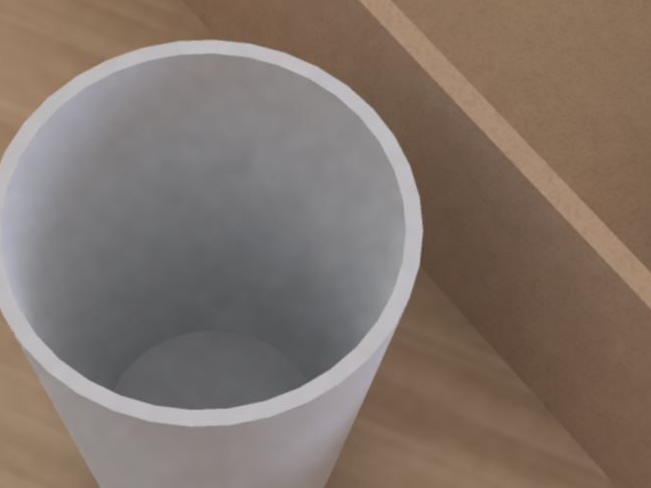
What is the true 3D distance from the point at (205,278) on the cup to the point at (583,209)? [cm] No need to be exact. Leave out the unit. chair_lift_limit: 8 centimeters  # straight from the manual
9

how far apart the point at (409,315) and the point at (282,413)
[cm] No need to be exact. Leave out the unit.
12

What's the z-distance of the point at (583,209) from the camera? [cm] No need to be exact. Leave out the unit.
38

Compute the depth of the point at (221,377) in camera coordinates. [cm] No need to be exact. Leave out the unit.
44

